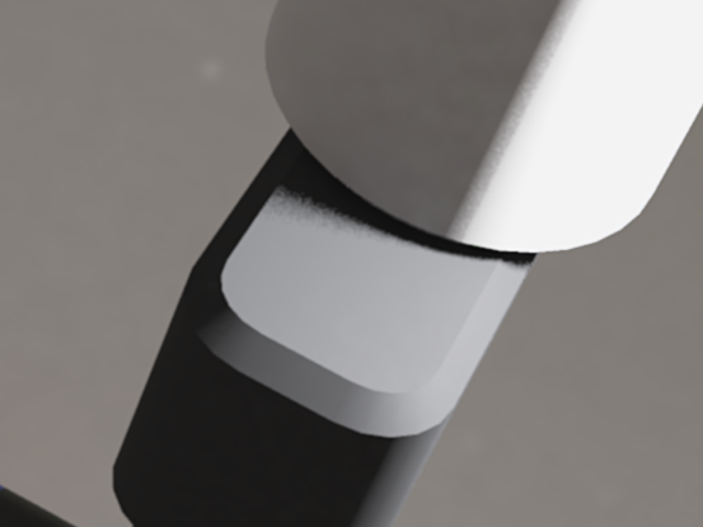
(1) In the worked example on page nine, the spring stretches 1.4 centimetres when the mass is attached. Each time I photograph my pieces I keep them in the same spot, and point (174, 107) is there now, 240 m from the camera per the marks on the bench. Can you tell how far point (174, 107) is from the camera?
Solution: 240 m can't be right. It looks like about 239.9 centimetres.
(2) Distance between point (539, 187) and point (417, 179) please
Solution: 1.5 centimetres
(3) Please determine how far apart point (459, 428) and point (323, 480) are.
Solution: 178.7 centimetres
